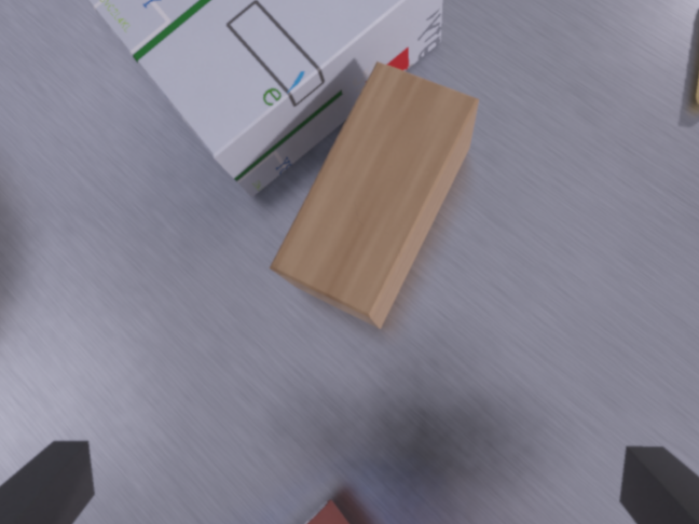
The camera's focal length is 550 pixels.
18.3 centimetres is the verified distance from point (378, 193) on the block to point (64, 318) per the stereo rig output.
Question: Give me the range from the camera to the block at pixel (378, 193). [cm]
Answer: That's 22.2 centimetres.

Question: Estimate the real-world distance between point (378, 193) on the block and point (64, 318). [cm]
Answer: Using the given value, 18.3 centimetres.

